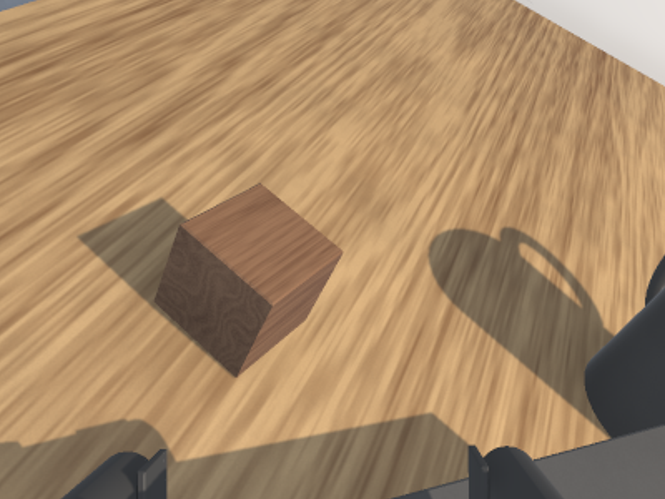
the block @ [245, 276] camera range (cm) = 23.4
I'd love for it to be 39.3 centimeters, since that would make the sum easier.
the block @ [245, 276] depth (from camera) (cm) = 23.4
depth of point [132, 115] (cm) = 34.6
